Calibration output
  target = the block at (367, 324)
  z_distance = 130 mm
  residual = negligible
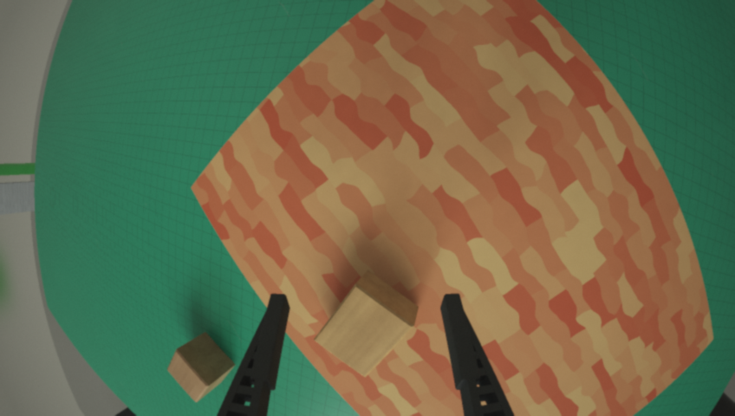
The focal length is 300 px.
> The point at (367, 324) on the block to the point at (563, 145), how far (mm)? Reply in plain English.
The segment joining the point at (367, 324) on the block and the point at (563, 145) has a length of 130mm.
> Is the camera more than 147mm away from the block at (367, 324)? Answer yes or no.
No
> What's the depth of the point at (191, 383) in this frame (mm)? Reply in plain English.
The camera depth at the point at (191, 383) is 158mm.
